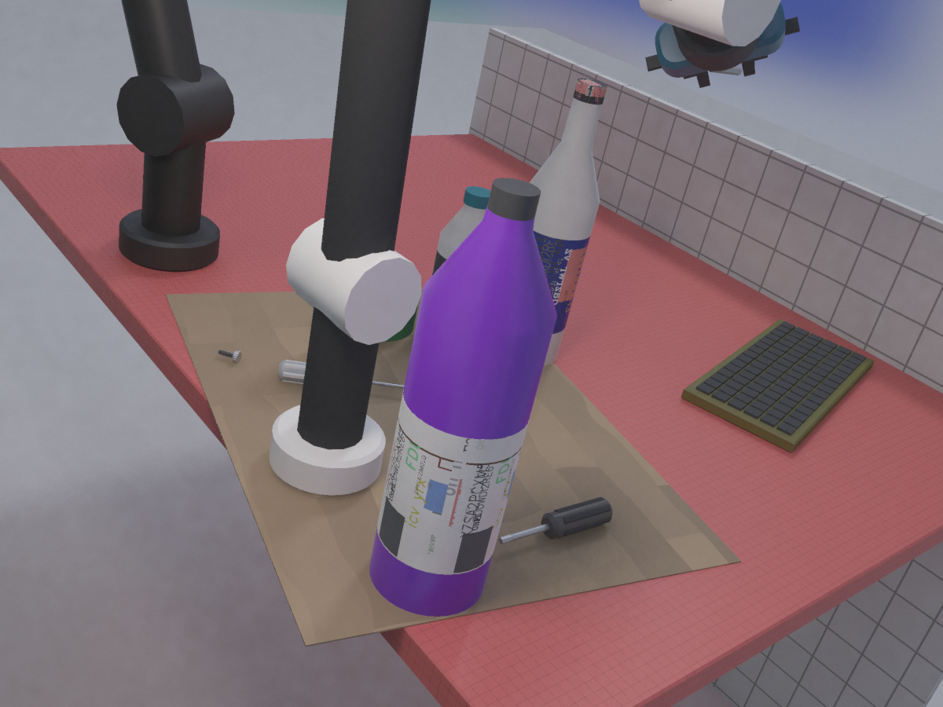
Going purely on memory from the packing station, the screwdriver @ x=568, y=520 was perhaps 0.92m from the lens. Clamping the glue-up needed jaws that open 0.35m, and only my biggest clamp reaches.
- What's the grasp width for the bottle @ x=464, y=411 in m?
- 0.084m
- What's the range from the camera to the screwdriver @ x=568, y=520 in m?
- 0.795m
